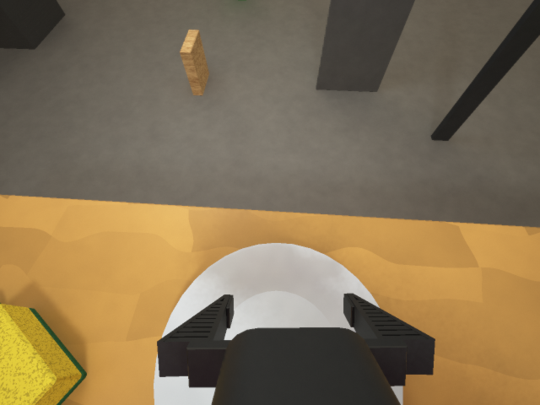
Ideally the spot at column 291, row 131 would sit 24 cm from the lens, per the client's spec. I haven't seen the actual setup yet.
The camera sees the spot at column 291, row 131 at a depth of 141 cm.
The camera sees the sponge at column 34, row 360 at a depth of 19 cm.
